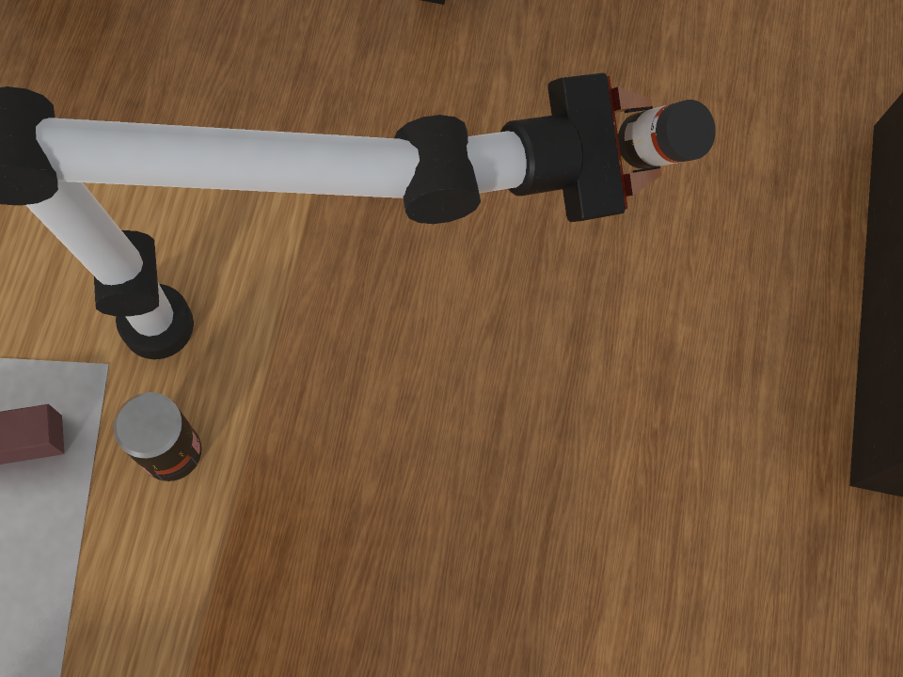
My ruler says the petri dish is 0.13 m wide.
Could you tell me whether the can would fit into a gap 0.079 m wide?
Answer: Yep.
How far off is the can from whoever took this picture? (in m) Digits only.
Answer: 0.99
